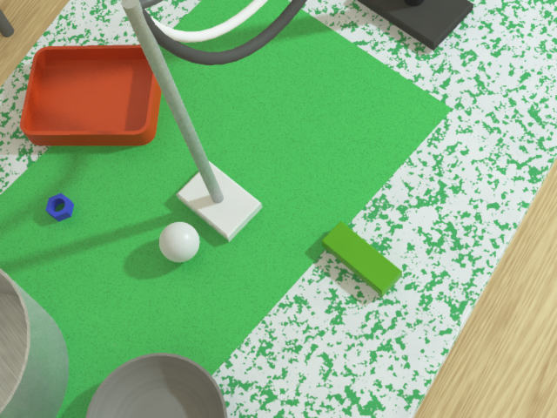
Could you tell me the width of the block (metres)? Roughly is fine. About 0.03 m
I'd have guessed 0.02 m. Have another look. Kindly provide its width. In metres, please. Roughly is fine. About 0.03 m
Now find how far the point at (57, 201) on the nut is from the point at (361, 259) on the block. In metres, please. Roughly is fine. About 0.35 m
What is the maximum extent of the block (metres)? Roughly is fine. About 0.09 m
